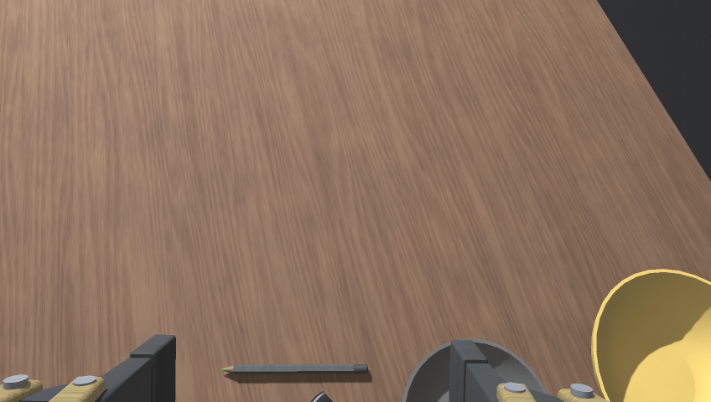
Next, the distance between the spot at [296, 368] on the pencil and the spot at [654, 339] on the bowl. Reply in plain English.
Around 34.8 cm, point to point.
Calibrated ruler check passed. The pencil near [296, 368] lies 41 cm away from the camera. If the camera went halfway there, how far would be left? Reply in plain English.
Going by the figure you gave, it's 20.5 cm.
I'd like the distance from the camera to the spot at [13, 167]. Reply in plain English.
The depth is 46.8 cm.
